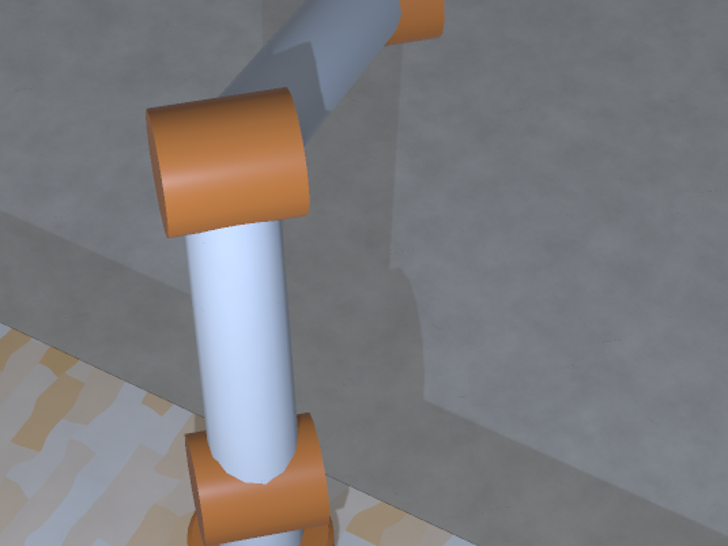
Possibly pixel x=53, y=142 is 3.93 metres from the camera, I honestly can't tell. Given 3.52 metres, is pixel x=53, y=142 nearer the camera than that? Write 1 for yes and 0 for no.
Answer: 1
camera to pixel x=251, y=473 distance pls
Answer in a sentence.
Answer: Pixel x=251, y=473 sits about 1.57 metres away.
